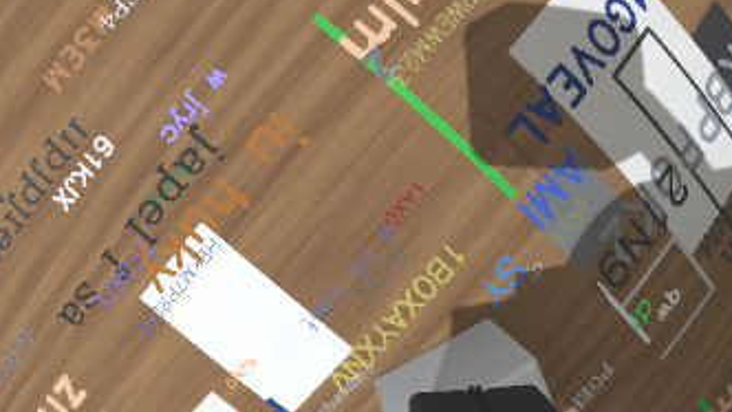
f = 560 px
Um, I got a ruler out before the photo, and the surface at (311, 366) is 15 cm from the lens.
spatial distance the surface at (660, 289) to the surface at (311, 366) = 11 cm
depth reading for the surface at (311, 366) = 15 cm
